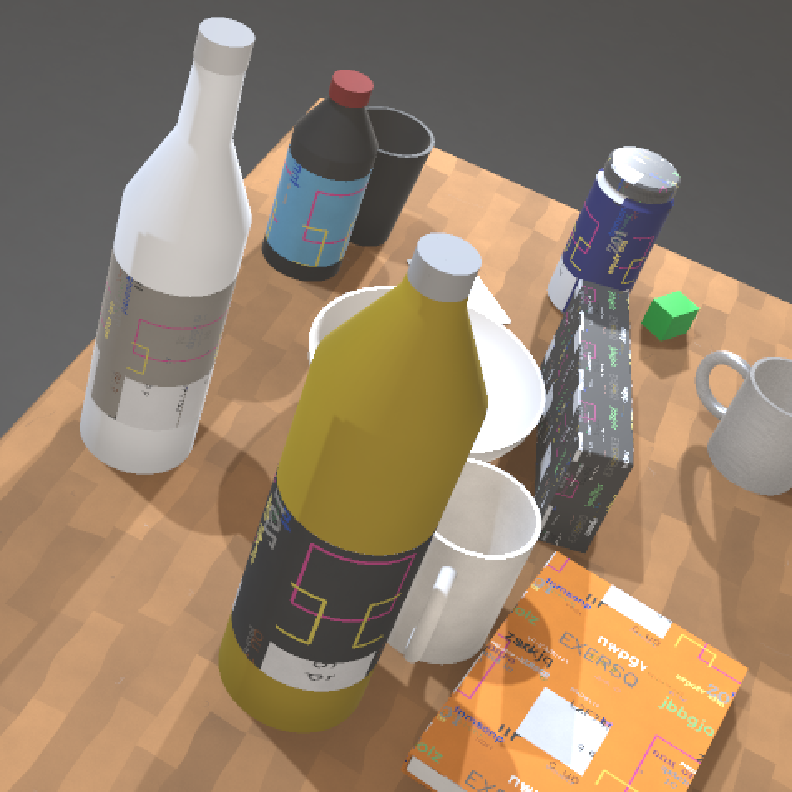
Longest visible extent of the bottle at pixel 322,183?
167 mm
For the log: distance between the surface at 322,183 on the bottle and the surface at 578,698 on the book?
418 mm
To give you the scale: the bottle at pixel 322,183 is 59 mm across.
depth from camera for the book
826 mm
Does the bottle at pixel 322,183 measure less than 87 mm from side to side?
yep
